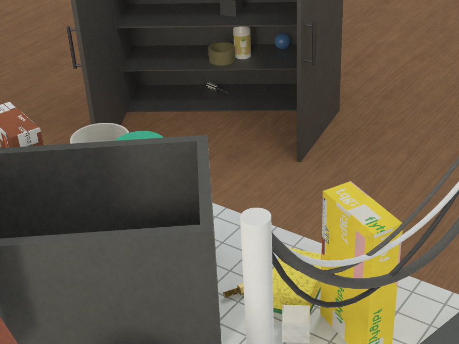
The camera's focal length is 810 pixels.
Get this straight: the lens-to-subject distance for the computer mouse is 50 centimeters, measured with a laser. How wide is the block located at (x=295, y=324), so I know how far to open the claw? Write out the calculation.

Distance from the camera: about 92.4 cm
Edge pixels: (281, 323), (309, 324)
Span in pixels = sqrt((309 - 281)^2 + (324 - 323)^2) = 28 px
Real span = distance from the camera * span in pixels / focal length = 92.4 * 28 / 810 = 3.2 cm
